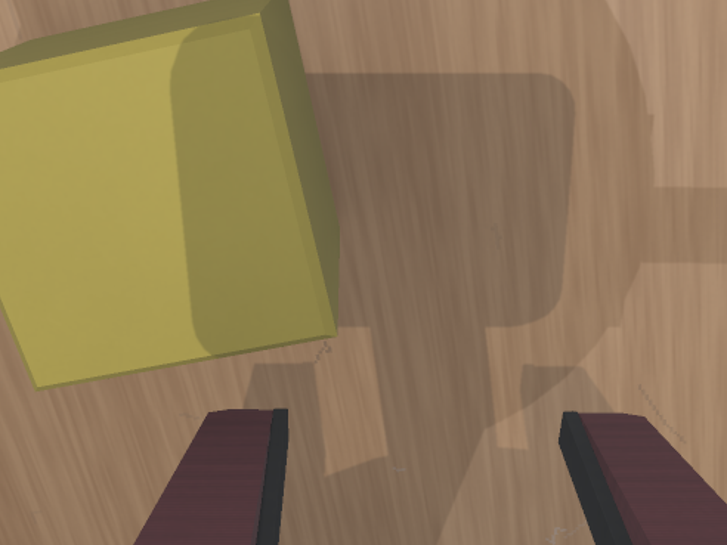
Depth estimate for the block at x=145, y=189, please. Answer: 8.1 cm
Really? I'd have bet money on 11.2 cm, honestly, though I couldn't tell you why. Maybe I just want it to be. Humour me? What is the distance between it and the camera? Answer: 8.1 cm
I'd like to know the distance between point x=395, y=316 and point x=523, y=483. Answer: 3.9 cm
